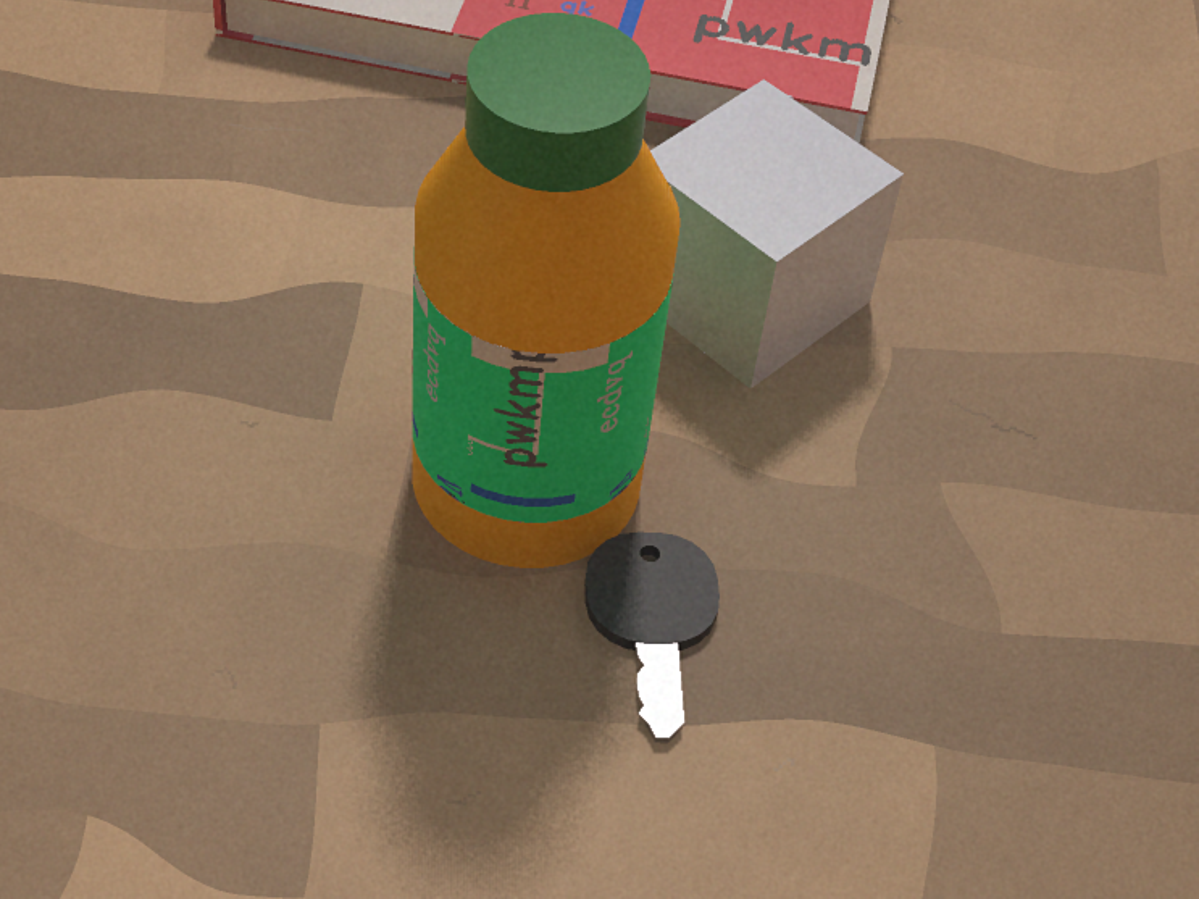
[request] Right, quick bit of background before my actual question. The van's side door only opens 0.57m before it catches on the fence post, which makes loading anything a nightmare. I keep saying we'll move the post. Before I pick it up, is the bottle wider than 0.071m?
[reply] No
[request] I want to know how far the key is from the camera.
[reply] The camera is 0.374m from the key.
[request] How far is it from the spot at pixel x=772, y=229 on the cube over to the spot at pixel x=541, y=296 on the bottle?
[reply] Approximately 0.083m.
